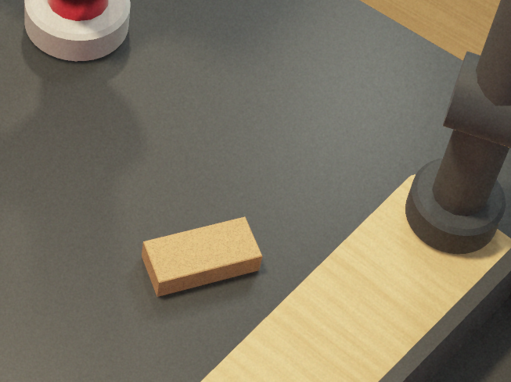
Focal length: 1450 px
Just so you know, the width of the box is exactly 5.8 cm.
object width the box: 5.8 cm
